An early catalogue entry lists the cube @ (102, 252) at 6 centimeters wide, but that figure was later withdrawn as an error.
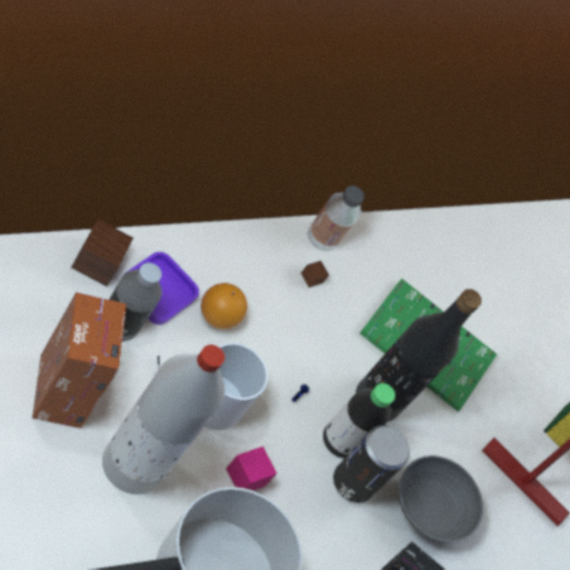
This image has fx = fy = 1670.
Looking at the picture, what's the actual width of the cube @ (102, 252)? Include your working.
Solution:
Distance ≈ 232.0 cm
Edges: (85, 243), (120, 262)
Size in the image = sqrt((120 - 85)^2 + (262 - 243)^2) = 40 px
True size = distance * size in the image / focal length = 232.0 * 40 / 1670 = 5.6 cm
